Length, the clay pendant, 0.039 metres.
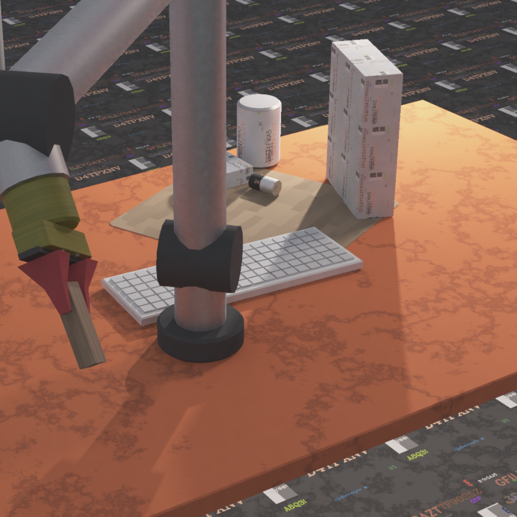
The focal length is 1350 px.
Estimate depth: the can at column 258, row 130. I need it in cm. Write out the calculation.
Physical size ~ 12.4 cm
Edge pixels: (257, 168), (259, 94)
Size in pixels = sqrt((259 - 257)**2 + (168 - 94)**2) = 74 px
Depth = focal length * physical size / size in pixels = 1350 * 12.4 / 74 = 226.2 cm
